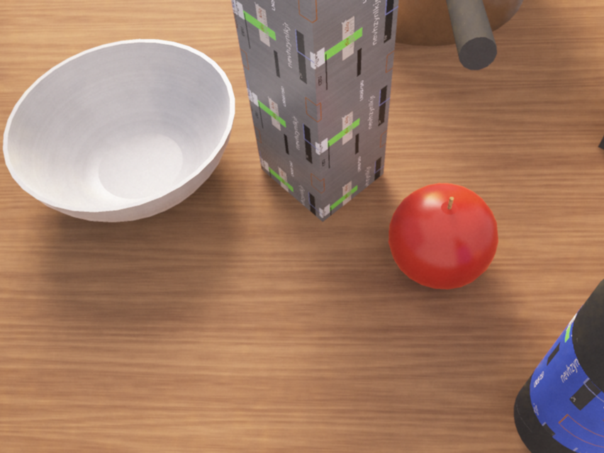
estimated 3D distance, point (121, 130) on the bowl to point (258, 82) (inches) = 7
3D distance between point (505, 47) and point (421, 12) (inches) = 3
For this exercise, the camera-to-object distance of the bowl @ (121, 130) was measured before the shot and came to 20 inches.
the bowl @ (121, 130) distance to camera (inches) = 20
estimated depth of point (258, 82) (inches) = 15
